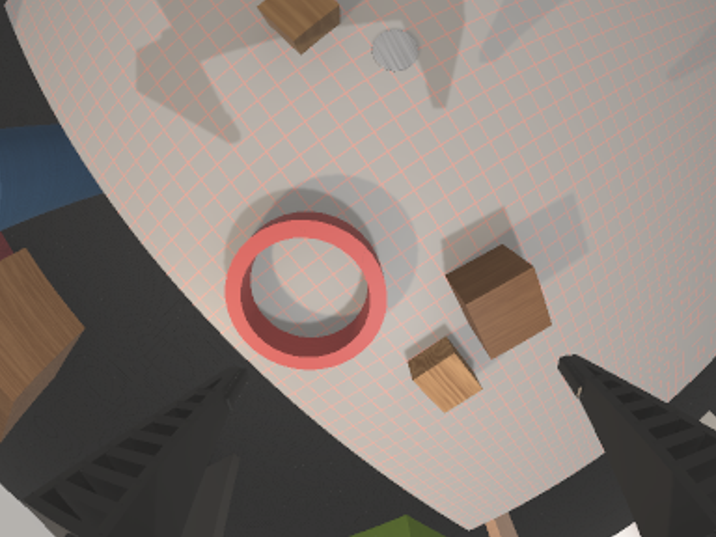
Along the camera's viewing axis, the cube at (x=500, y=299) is 7 inches out.
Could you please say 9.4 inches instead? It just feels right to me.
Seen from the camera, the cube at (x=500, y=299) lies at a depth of 7 inches.
